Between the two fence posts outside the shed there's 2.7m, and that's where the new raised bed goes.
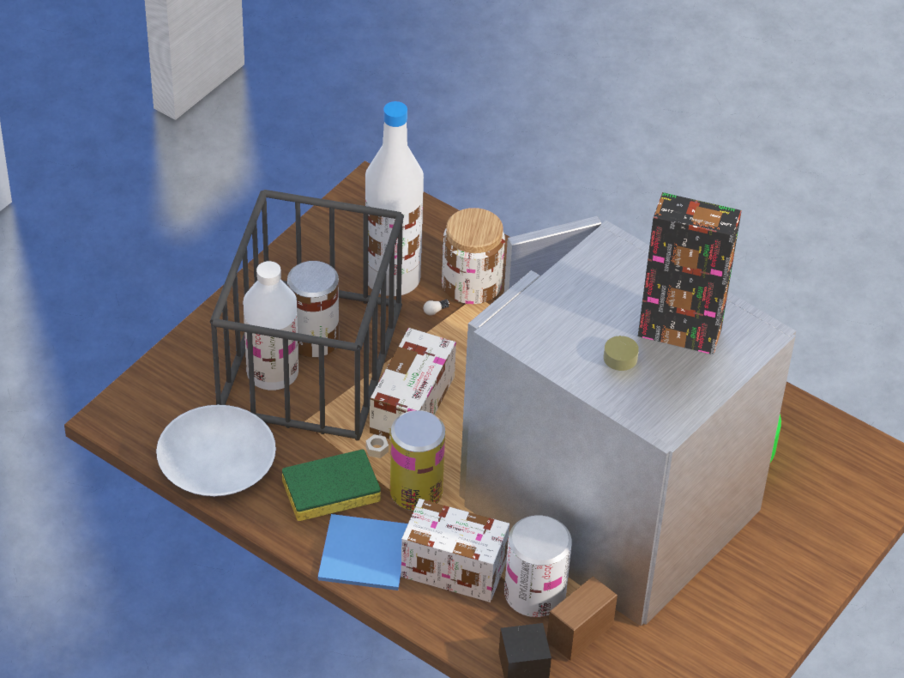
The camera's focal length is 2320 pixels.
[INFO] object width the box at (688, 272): 0.09m
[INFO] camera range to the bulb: 3.11m
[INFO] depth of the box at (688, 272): 2.56m
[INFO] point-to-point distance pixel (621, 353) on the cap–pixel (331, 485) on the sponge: 0.46m
